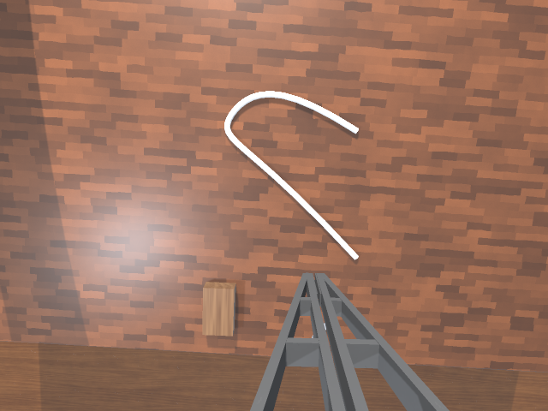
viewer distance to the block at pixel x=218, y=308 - 0.426 m
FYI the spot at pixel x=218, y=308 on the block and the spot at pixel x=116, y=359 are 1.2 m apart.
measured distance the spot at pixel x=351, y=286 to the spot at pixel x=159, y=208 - 0.25 m
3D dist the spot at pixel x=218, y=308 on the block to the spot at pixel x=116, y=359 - 1.2 m
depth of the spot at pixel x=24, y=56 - 0.386 m
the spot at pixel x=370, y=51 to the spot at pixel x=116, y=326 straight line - 0.444 m
